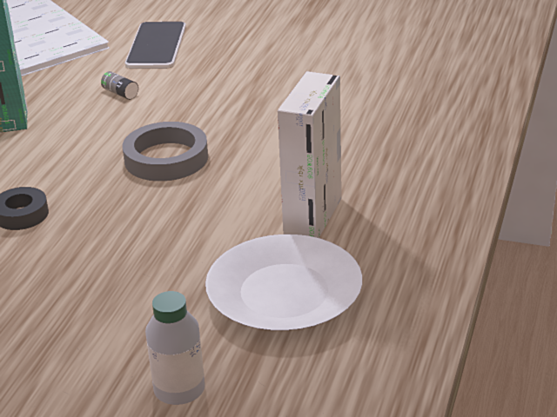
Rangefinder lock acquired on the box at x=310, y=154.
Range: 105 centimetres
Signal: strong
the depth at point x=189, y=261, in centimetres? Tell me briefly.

108.8 centimetres from the camera.

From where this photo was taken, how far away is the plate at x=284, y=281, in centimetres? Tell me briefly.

104.9 centimetres.

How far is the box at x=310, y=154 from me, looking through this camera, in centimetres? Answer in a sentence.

The camera is 105 centimetres from the box at x=310, y=154.

